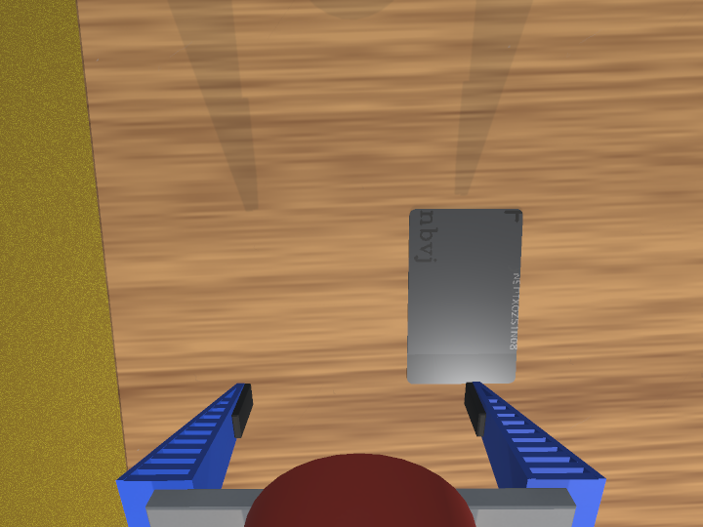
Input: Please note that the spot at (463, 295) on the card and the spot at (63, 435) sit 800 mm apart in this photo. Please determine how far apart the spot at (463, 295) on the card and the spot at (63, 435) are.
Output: 800 mm.
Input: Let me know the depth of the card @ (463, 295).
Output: 140 mm.
